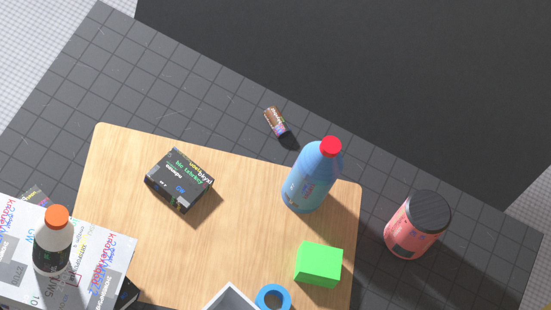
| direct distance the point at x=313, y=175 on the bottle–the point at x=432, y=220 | 19 centimetres. |
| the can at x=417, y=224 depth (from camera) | 160 centimetres. |
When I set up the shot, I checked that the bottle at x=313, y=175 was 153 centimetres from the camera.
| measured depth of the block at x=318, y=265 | 156 centimetres. |
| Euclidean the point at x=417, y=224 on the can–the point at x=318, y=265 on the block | 15 centimetres. |
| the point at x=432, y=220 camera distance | 155 centimetres. |
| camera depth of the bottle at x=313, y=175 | 153 centimetres. |
